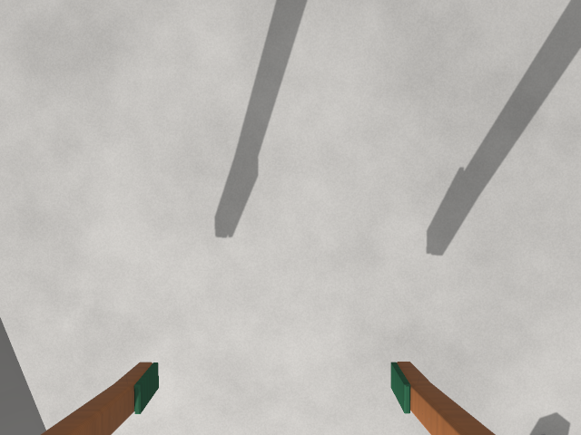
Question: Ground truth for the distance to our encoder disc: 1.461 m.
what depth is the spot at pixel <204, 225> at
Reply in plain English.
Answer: Seen from the camera, the spot at pixel <204, 225> lies at a depth of 0.174 m.

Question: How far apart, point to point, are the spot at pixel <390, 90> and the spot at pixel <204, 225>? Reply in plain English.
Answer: In the real scene, the spot at pixel <390, 90> and the spot at pixel <204, 225> are separated by 0.097 m, point to point.

